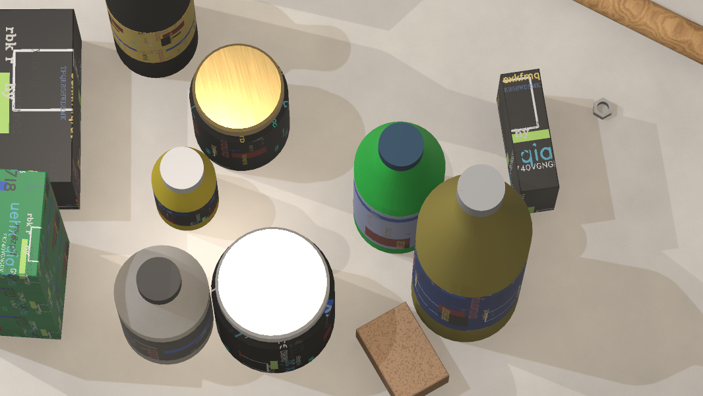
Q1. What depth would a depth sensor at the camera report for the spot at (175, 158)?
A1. 2.48 m.

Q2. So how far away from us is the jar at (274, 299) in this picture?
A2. 2.44 m.

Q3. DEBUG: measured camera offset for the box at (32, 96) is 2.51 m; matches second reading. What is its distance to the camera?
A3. 2.51 m.

